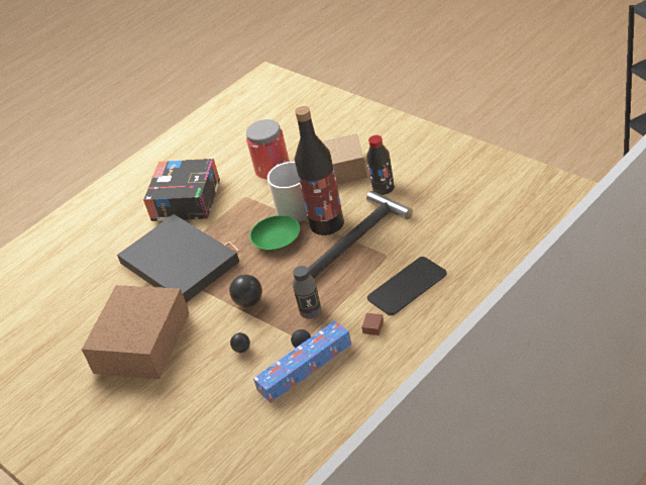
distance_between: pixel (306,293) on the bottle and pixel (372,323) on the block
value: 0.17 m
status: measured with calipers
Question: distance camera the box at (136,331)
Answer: 2.36 m

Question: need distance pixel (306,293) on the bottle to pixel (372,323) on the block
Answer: 0.17 m

